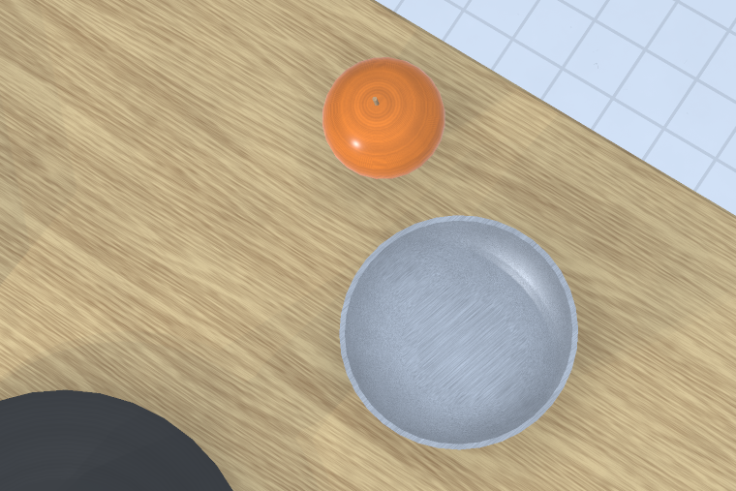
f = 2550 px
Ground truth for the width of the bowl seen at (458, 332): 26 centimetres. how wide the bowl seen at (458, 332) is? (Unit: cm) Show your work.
True span = 26.0 cm (as stated)
There's nothing to calculate: the width is 26.0 cm.
